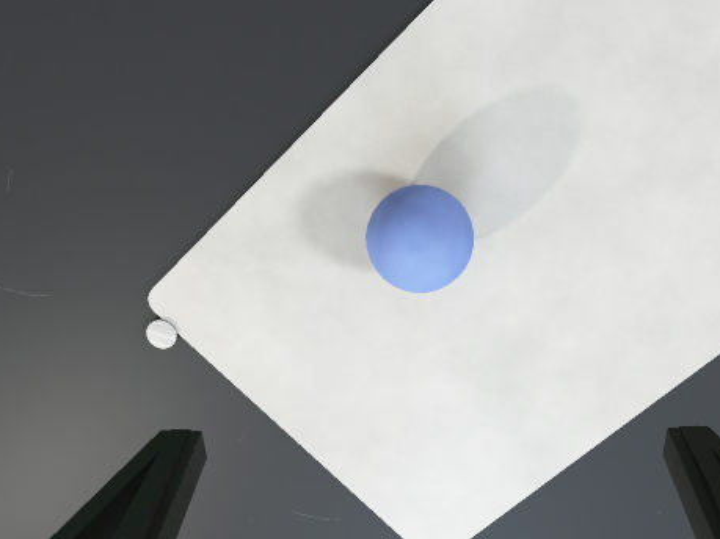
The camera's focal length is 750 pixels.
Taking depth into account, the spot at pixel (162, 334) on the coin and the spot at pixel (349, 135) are 6.6 in apart.
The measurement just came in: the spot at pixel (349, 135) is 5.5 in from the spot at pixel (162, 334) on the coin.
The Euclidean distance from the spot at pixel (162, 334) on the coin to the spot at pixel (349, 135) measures 5.5 in.
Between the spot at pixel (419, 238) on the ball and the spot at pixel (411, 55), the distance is 3.3 in.
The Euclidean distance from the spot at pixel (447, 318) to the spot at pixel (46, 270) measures 8 in.
